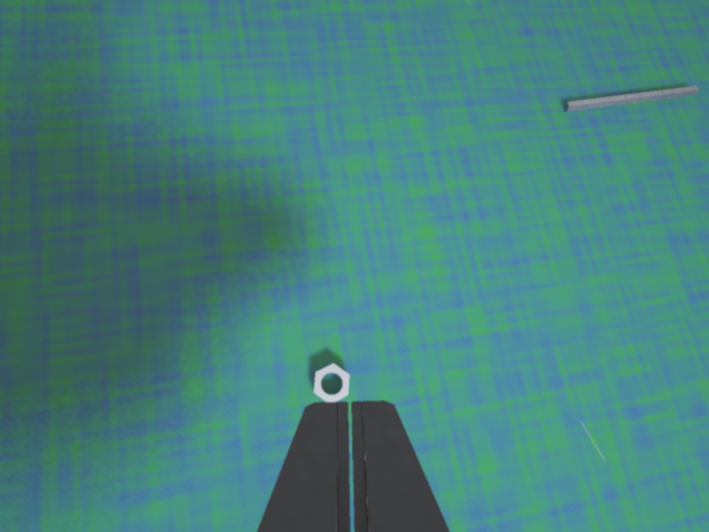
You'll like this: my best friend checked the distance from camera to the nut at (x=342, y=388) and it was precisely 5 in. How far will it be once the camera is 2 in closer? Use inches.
3
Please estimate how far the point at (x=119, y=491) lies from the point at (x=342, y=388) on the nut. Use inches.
3
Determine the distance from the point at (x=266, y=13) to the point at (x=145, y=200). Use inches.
3
